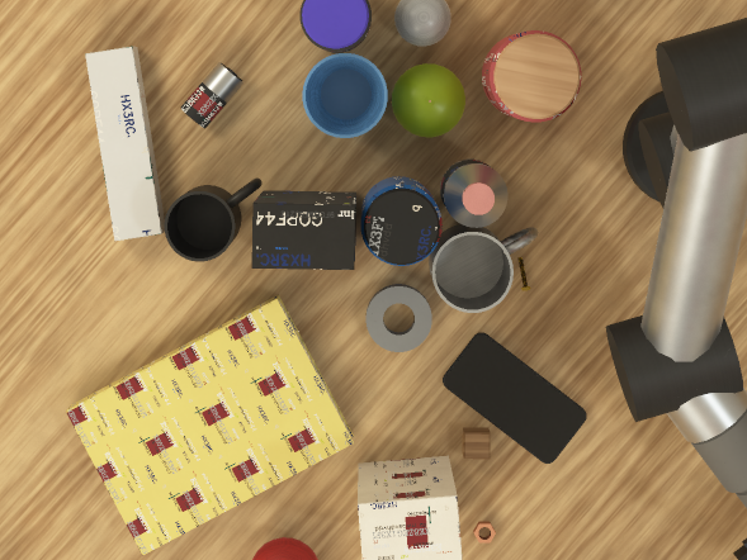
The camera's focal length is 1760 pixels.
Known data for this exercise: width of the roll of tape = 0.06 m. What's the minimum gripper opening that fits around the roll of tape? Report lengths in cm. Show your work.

Actual span ~ 6.0 cm, as given
No estimate is needed, so the answer is 6.0 cm.
